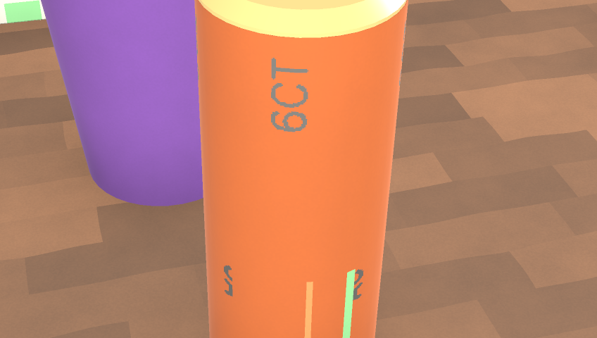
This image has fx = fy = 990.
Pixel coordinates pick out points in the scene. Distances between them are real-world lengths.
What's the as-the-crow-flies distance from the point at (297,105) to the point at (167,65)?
11 centimeters

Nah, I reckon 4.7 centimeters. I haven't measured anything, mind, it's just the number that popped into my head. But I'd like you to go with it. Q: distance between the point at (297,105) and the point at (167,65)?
11 centimeters

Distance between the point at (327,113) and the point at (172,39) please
10.6 centimeters

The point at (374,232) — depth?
27.3 centimeters

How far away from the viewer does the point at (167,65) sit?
33.3 centimeters

